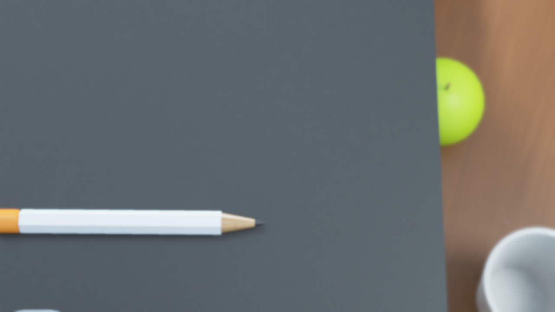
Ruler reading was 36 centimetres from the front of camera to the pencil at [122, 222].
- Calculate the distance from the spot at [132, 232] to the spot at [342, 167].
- About 7.5 centimetres
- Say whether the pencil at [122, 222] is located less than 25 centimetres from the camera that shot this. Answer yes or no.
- No
